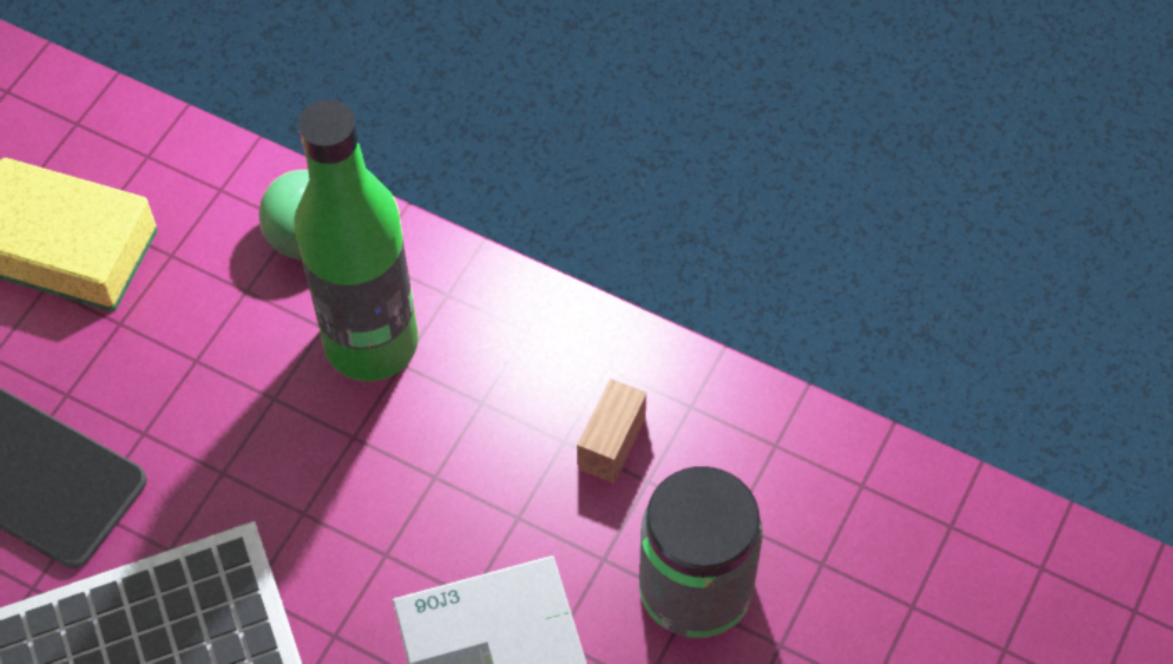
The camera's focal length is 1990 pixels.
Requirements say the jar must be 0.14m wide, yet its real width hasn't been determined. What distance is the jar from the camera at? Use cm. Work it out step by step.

Physical span ≈ 6.4 cm
Edge pixels: (641, 549), (758, 554)
Span in pixels = √((758 − 641)² + (554 − 549)²) = 117 px
Distance = focal length × physical span ÷ span in pixels = 1990 × 6.4 ÷ 117 = 108.9 cm
